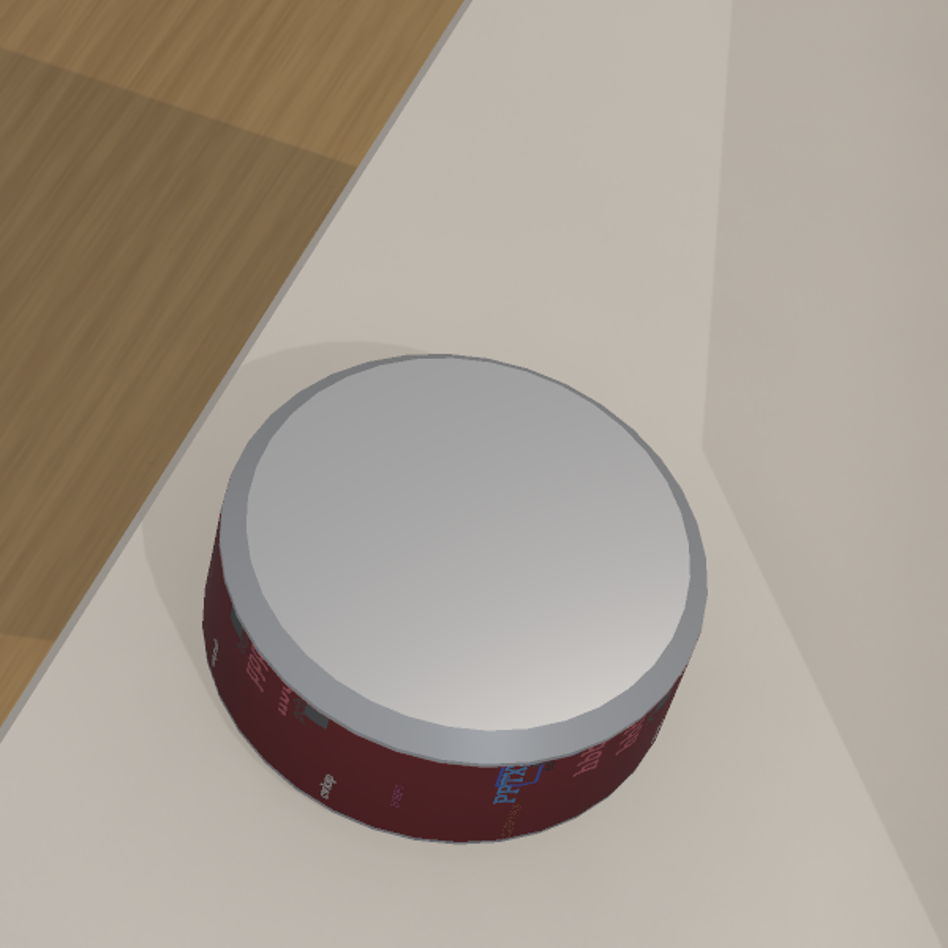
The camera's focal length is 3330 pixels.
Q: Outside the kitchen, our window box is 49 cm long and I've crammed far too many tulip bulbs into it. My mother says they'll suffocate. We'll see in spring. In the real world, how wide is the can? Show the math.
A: Depth ≈ 56.5 cm
Opposite edges: (215, 540), (690, 659)
Span in the image = √((690 - 215)² + (659 - 540)²) = 490 px
Actual span = depth × span in the image / focal length = 56.5 × 490 / 3330 = 8.3 cm
